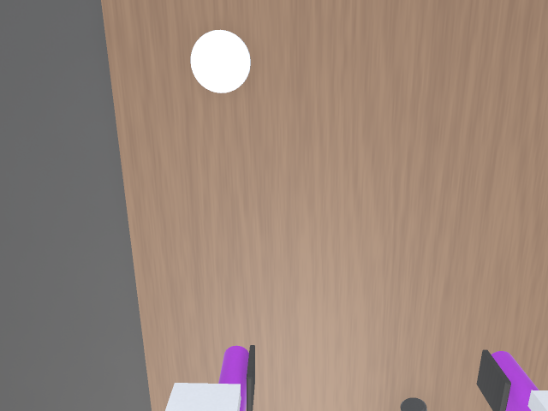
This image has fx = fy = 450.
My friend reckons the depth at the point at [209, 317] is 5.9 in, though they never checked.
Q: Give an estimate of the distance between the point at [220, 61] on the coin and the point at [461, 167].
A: 4.1 in
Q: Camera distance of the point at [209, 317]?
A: 8.1 in
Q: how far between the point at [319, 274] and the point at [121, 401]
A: 4.8 in
